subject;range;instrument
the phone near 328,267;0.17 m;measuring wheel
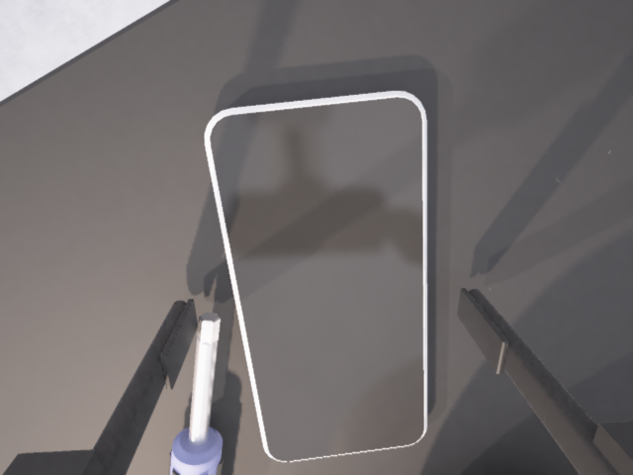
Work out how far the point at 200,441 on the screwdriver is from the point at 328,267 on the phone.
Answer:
0.107 m
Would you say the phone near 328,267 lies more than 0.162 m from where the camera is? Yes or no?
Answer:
Yes
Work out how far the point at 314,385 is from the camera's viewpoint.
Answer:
0.191 m
